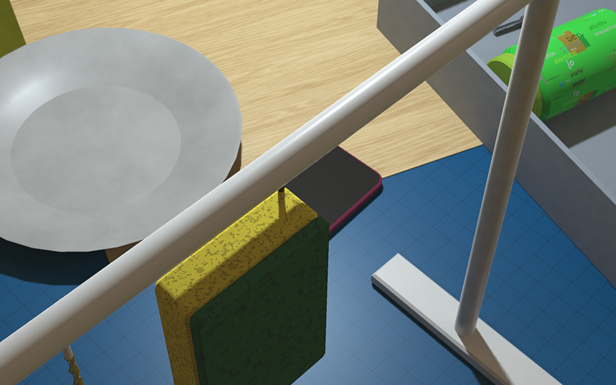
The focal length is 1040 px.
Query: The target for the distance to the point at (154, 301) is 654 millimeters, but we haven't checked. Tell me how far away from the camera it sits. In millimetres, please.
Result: 790 millimeters
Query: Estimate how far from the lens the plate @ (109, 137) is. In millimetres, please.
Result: 886 millimeters
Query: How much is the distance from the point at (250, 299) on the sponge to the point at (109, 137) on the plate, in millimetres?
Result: 502 millimeters
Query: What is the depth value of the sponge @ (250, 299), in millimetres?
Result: 414 millimeters
